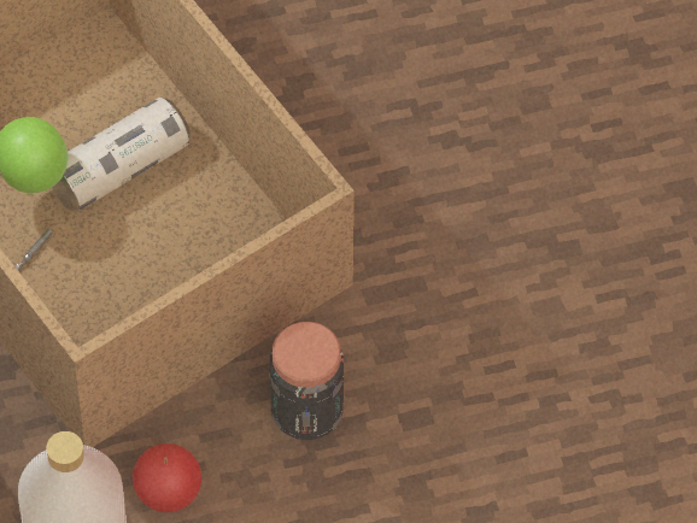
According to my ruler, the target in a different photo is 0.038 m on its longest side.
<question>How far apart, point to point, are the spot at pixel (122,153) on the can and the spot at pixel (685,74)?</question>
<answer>0.55 m.</answer>
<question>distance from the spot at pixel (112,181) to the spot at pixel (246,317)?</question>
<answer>0.21 m.</answer>
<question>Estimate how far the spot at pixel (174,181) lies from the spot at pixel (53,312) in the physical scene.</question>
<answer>0.18 m.</answer>
